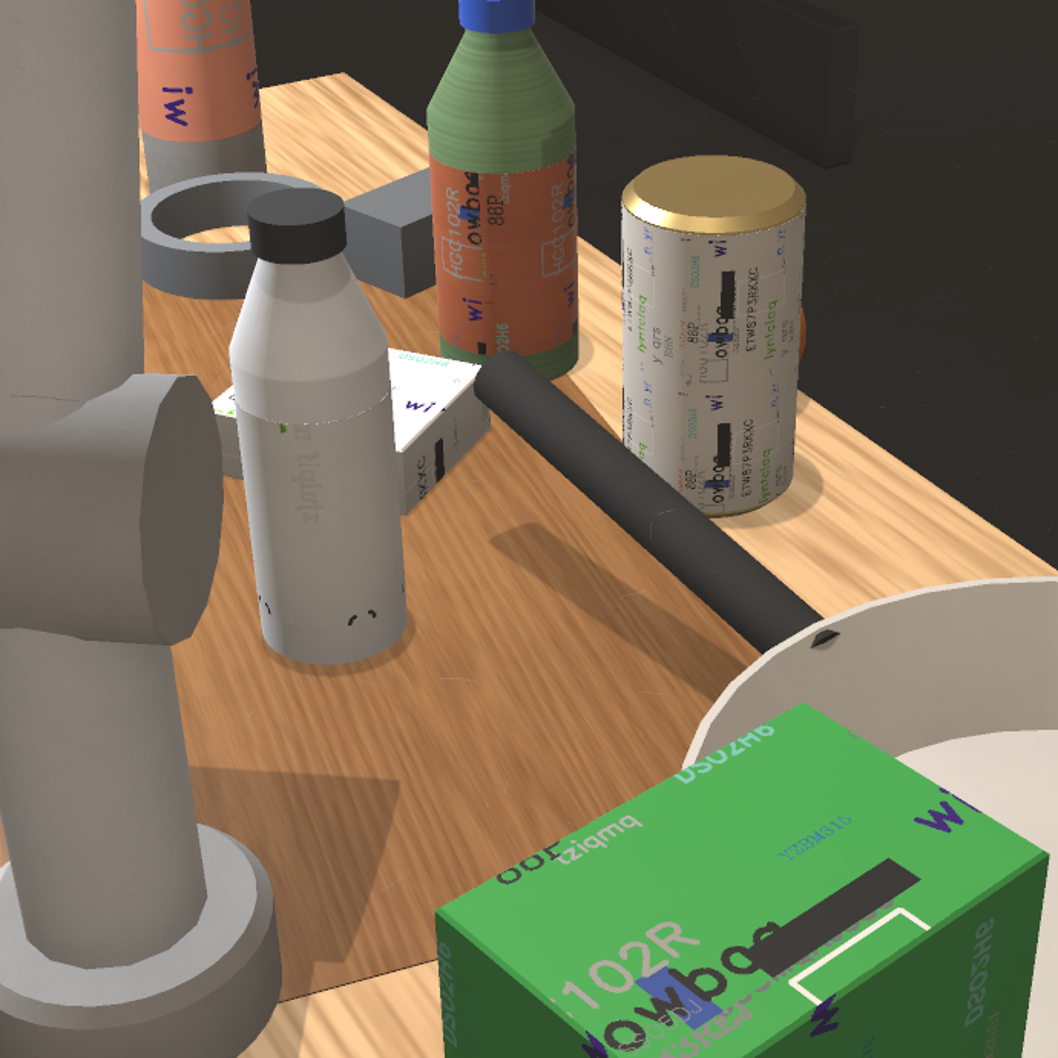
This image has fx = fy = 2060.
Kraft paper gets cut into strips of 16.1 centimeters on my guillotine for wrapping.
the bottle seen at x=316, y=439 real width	5 centimeters
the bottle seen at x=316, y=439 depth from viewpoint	65.4 centimeters
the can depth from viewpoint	73.1 centimeters
